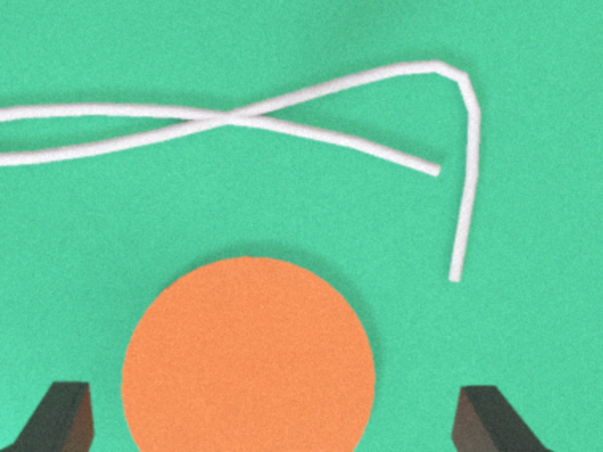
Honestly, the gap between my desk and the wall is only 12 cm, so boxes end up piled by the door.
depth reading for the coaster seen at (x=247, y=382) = 22.6 cm
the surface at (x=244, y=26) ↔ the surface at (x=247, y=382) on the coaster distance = 13.7 cm
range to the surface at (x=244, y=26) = 23.6 cm
